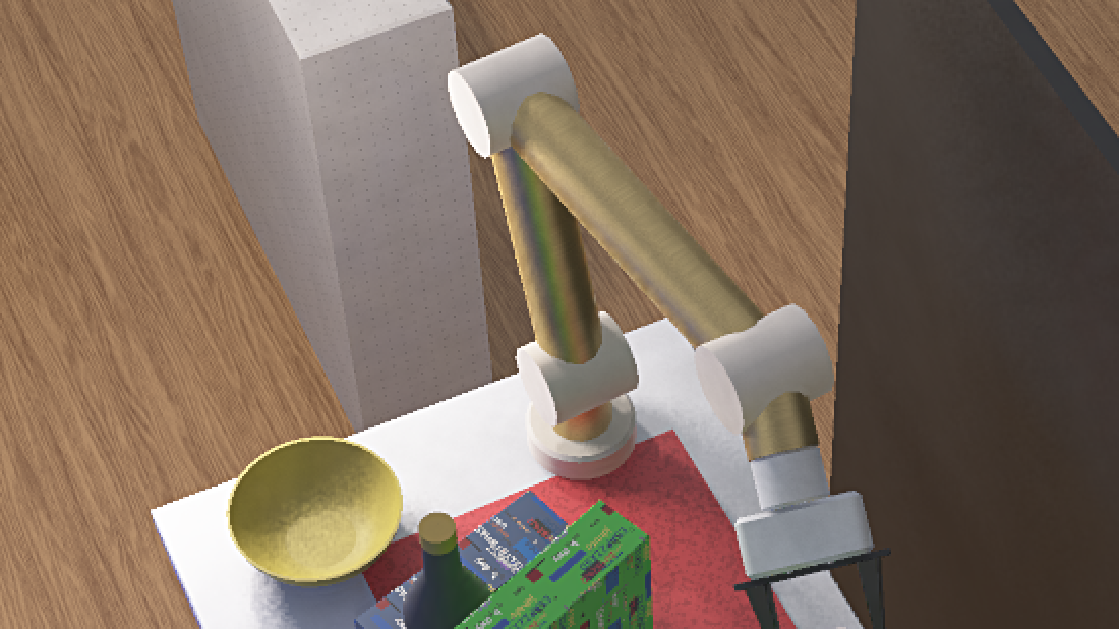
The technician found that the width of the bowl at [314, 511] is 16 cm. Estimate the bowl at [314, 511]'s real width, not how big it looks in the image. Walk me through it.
Actual size ≈ 16.0 cm, as given
Answer: 16.0 cm
